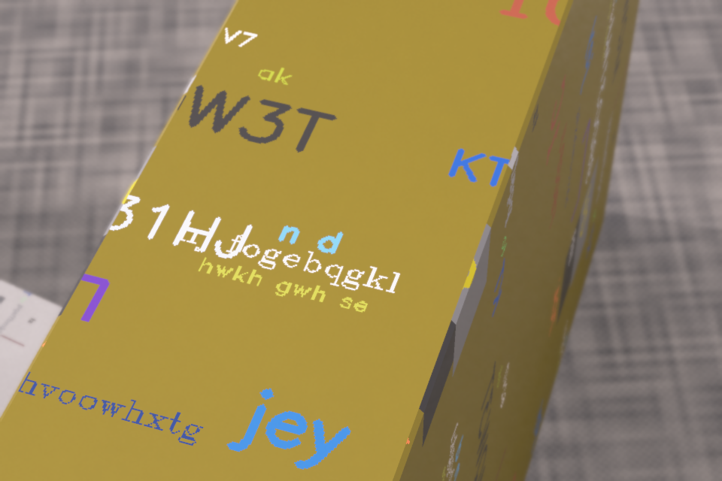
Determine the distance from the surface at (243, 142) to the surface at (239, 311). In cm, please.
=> 3.7 cm
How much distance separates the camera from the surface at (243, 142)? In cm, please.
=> 28 cm
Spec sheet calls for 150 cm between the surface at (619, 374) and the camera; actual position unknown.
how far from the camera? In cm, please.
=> 48.8 cm
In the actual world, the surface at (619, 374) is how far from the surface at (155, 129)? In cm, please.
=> 17.7 cm
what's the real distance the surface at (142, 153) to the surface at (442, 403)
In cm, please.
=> 30.3 cm
